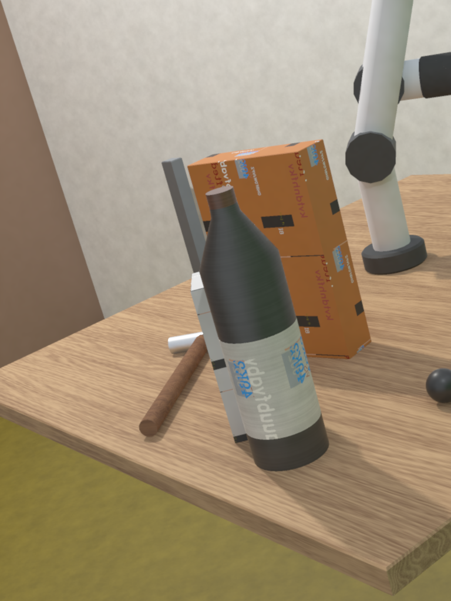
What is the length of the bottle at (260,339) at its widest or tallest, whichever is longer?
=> 31.6 cm
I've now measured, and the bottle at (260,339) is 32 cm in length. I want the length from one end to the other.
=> 32 cm
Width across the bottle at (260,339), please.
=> 8.7 cm
